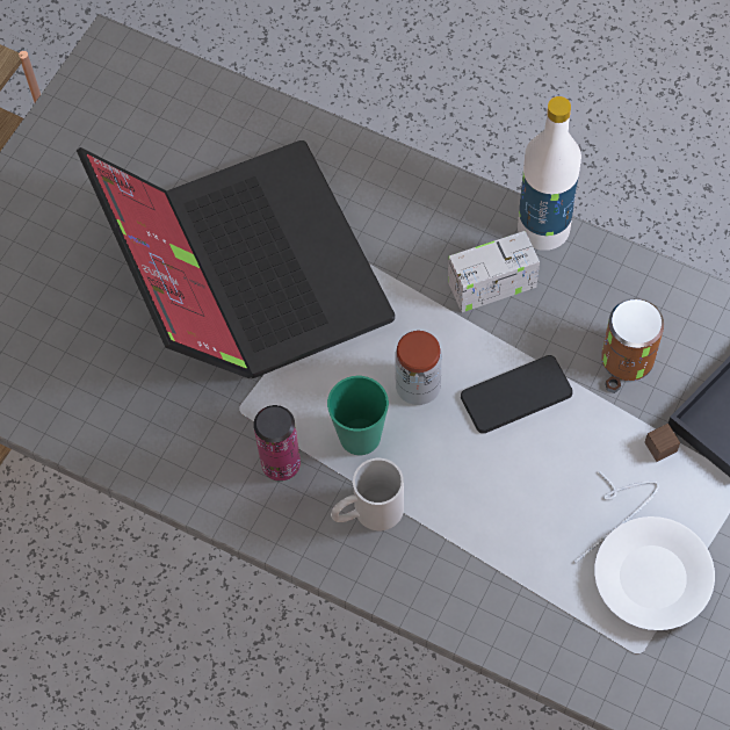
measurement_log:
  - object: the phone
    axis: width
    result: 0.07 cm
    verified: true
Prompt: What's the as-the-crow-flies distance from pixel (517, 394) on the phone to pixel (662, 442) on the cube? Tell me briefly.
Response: They're about 0.21 metres apart.

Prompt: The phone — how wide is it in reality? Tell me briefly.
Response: Roughly 0.07 metres. The 0.07 cm figure must have the wrong number or unit.

